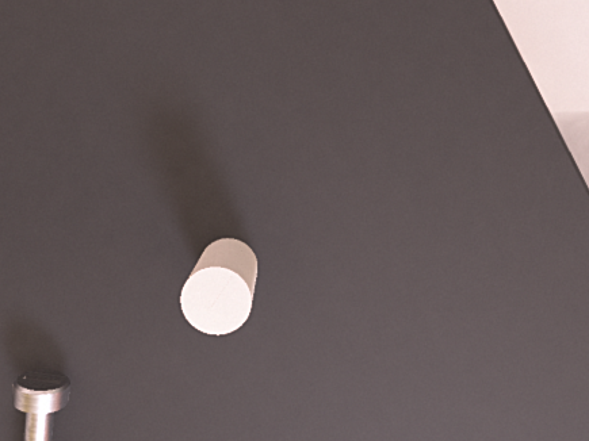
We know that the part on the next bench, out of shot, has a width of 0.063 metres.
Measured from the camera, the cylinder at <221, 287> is 0.175 metres away.
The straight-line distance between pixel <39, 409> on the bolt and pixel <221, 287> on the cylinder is 0.085 metres.
